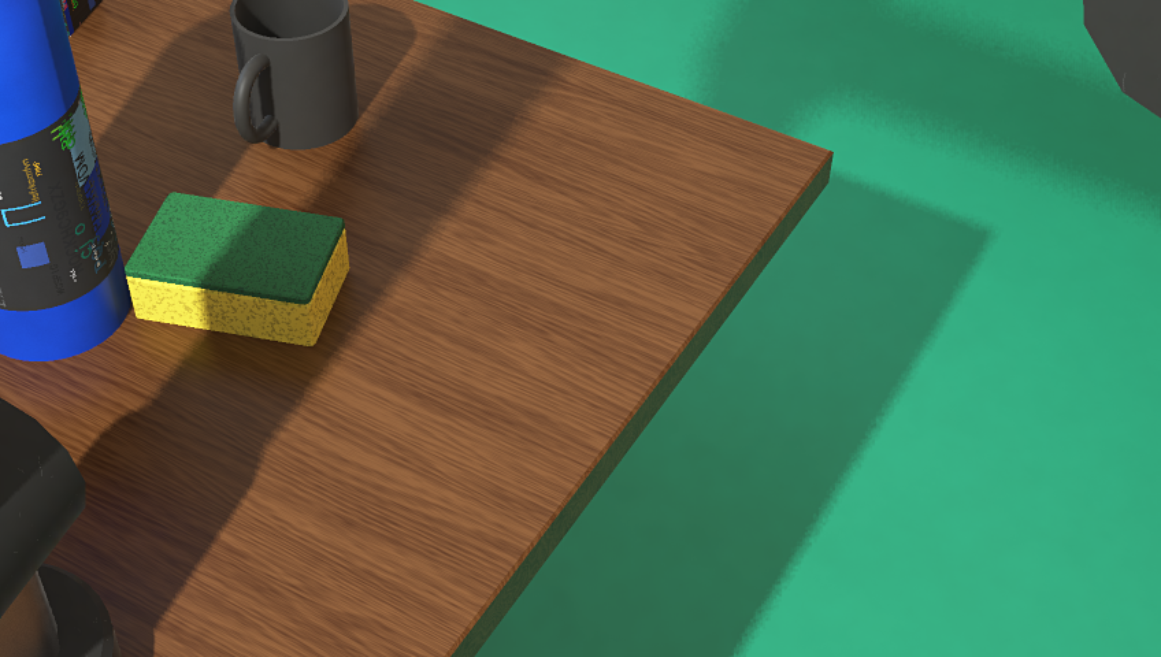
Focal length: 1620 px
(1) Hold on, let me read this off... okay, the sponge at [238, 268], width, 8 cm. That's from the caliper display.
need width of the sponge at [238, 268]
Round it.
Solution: 8 cm
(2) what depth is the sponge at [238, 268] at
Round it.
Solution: Approximately 94 cm
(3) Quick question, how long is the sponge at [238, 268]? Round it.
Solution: Approximately 12 cm
